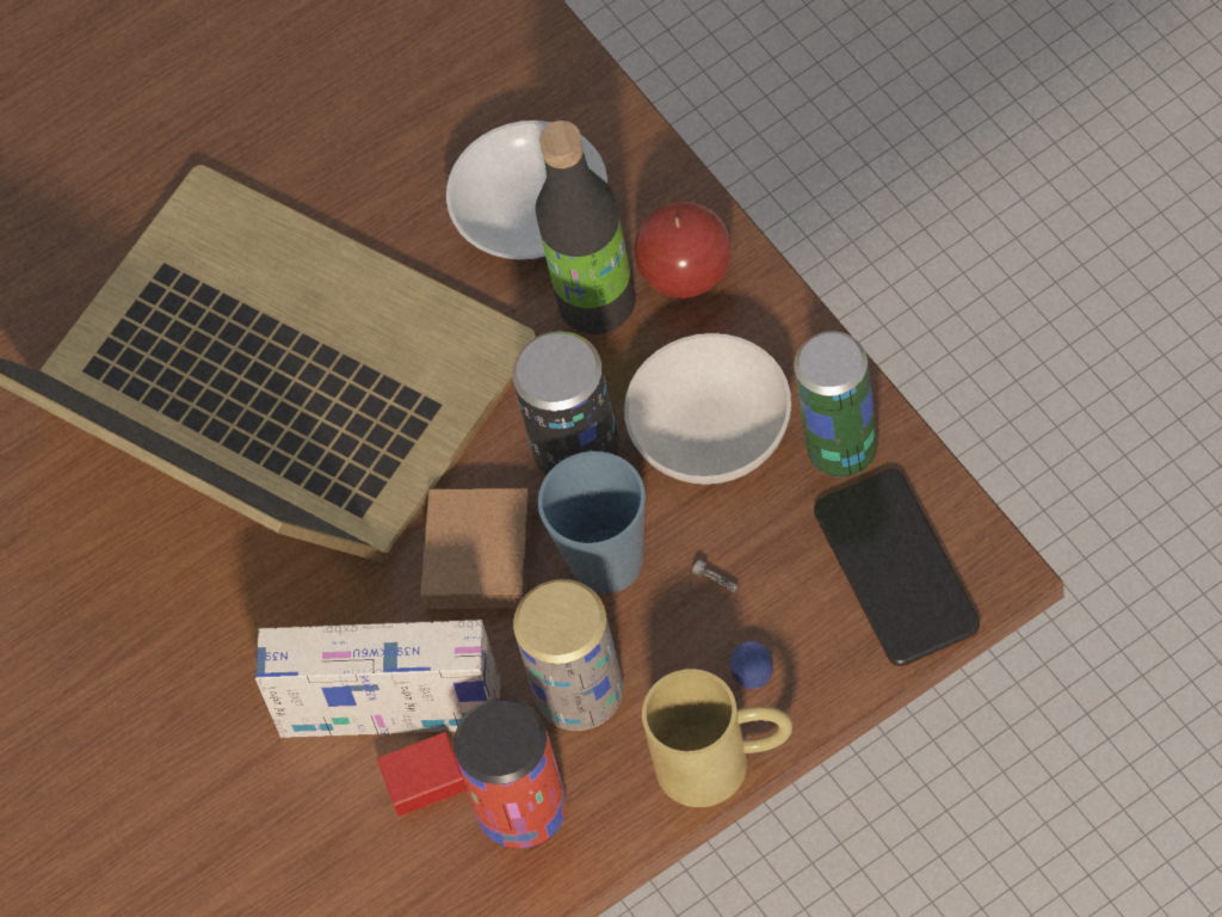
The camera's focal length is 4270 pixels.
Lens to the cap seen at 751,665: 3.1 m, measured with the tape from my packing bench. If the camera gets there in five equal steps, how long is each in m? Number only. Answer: 0.62
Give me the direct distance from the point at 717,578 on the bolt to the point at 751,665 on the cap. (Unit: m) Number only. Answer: 0.08
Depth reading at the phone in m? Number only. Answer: 3.13
